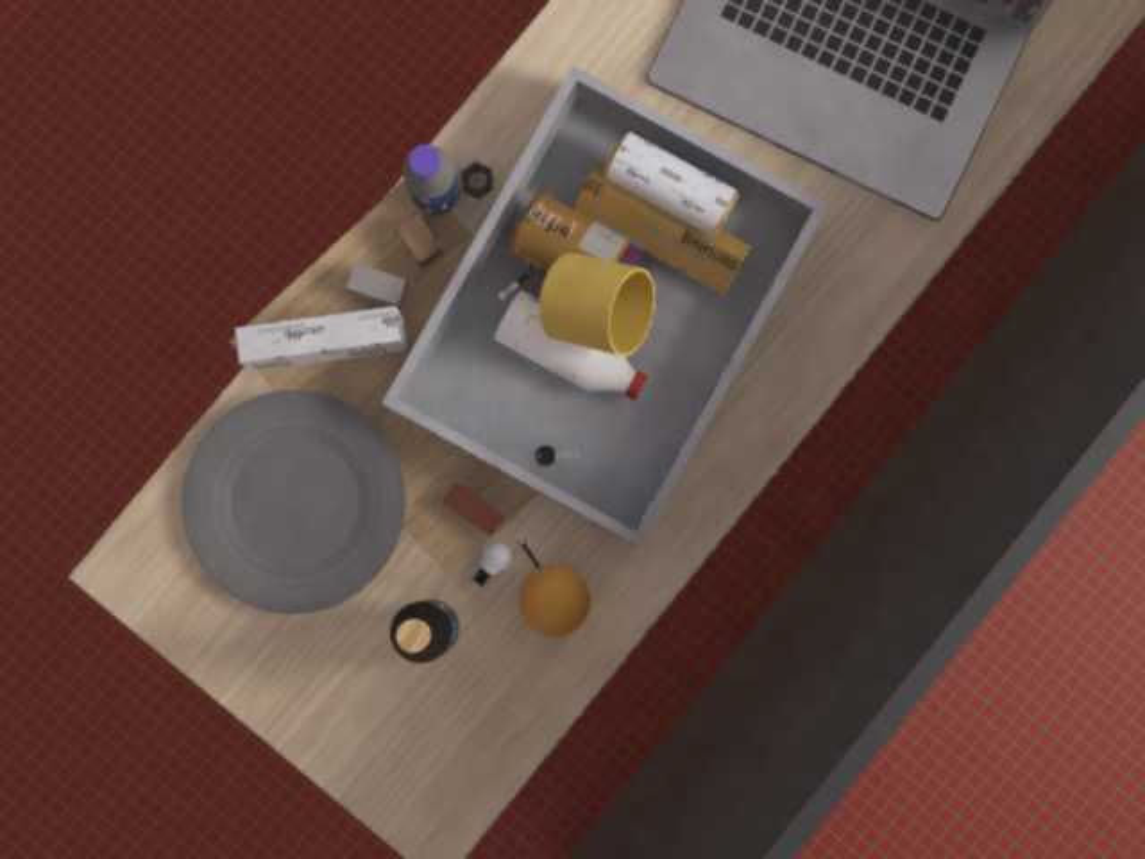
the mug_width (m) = 0.08
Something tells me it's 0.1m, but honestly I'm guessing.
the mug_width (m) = 0.08
